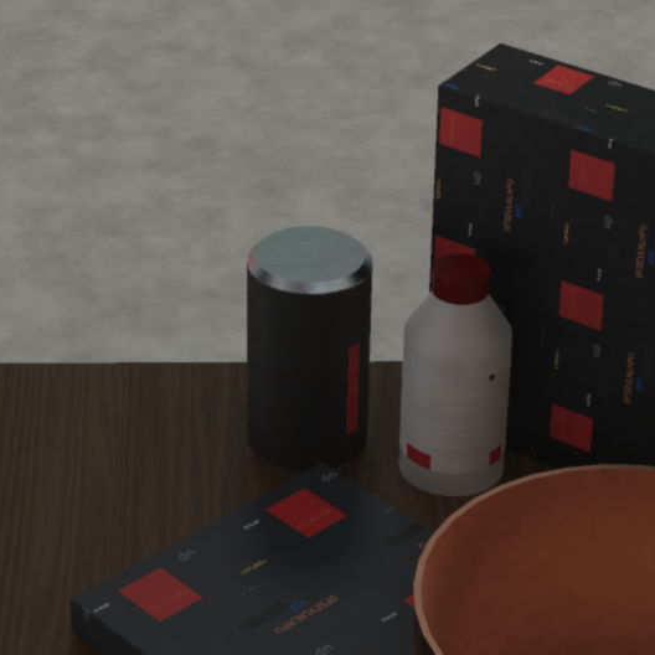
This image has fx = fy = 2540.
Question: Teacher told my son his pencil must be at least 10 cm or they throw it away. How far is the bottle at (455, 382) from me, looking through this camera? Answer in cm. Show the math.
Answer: True size ≈ 13.3 cm
Endpoints: (450, 495), (461, 254)
Apparent size = sqrt((461 - 450)^2 + (495 - 254)^2) = 241 px
Distance = focal length * true size / apparent size = 2540 * 13.3 / 241 = 140.2 cm
